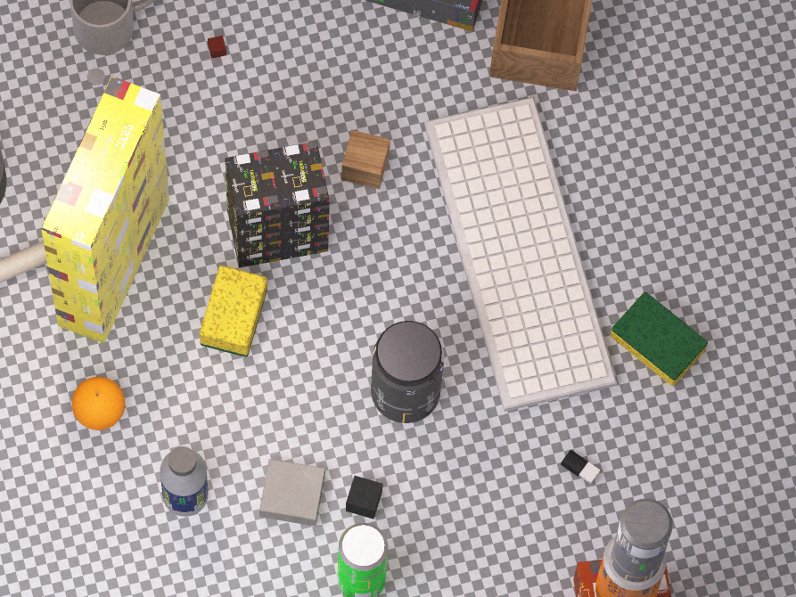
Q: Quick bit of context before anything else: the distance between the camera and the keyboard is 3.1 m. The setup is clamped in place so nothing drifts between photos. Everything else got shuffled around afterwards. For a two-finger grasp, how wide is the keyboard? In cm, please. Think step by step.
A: Depth: about 310.0 cm (as stated)
Edges: (465, 268), (574, 238)
Size in pixels = sqrt((574 - 465)^2 + (268 - 238)^2) = 113 px
Focal length: about 3800 px
Real size = depth * size in pixels / focal length = 310.0 * 113 / 3800 = 9.2 cm
